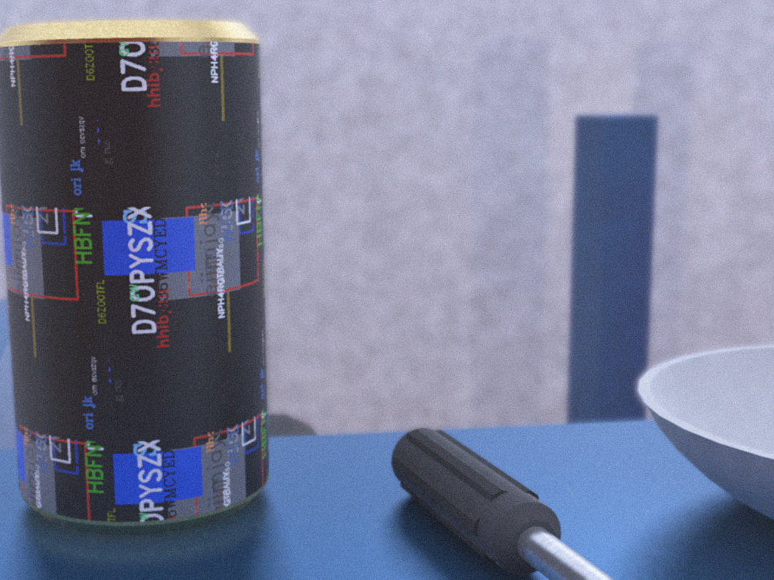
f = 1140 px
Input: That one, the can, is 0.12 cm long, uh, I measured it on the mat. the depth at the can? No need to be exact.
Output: 0.26 m
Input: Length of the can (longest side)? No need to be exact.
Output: Roughly 0.12 m. The 0.12 cm figure must have the wrong number or unit.
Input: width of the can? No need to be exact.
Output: 0.06 m
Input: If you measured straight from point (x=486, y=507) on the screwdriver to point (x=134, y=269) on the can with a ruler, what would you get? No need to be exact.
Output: 0.1 m
